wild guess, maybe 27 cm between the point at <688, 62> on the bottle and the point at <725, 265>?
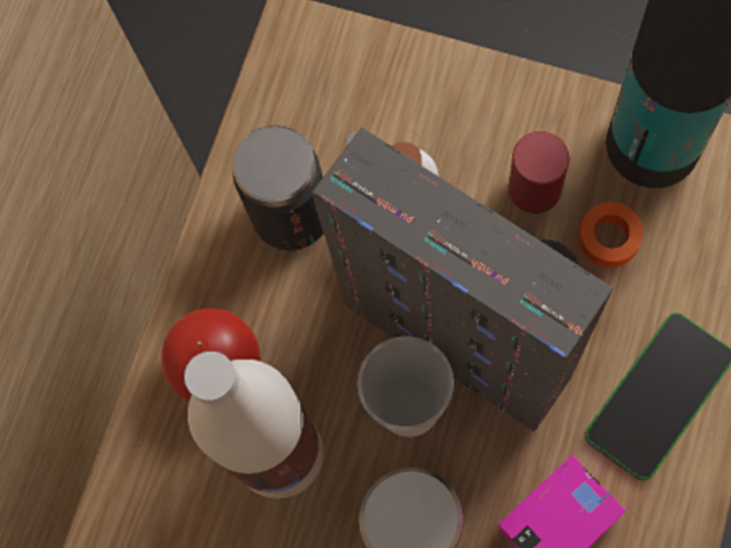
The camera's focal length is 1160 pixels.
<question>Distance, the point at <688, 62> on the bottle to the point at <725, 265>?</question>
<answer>25.5 cm</answer>
